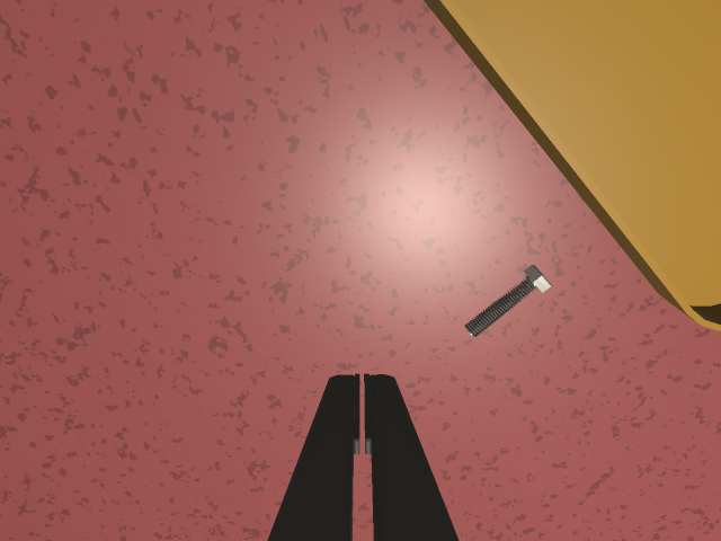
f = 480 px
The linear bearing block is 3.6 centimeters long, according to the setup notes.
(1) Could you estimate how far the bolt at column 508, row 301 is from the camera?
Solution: 21.6 centimeters
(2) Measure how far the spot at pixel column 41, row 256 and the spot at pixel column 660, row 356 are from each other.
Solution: 29.9 centimeters
